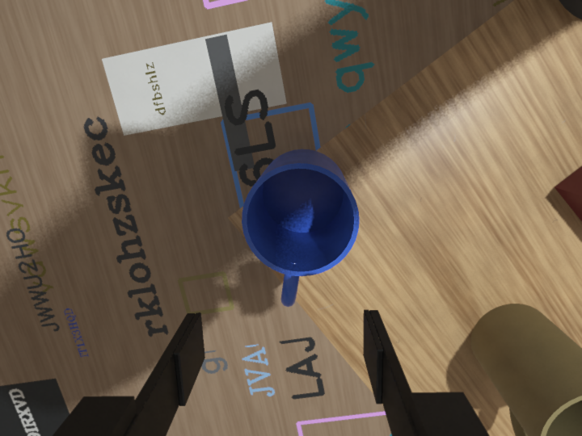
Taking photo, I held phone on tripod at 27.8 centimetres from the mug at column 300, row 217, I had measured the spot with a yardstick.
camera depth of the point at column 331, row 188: 27.2 centimetres.
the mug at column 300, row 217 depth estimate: 27.8 centimetres.
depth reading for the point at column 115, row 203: 28.6 centimetres.
